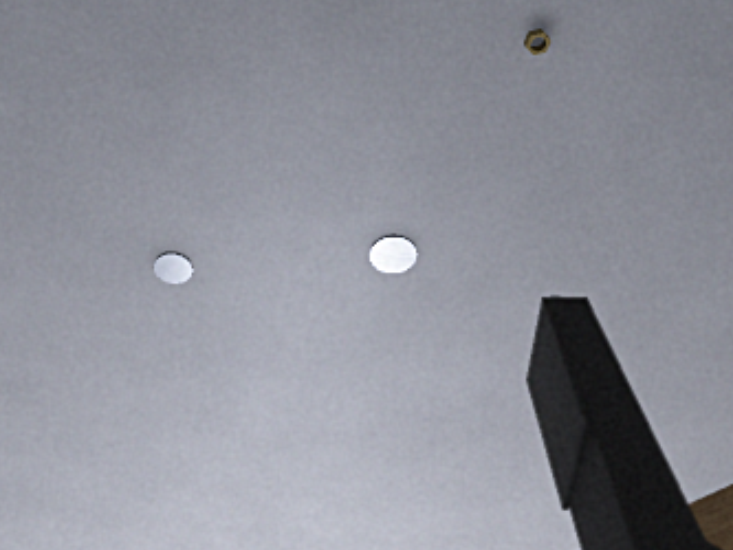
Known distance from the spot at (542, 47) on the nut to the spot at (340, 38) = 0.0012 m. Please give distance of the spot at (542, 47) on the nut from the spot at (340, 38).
It looks closer to 0.089 m, so I'd double-check that 0.0012 m.

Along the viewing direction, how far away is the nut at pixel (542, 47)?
Roughly 0.368 m

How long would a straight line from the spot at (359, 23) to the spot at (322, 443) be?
Roughly 0.284 m

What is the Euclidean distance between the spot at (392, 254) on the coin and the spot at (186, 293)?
Roughly 0.116 m

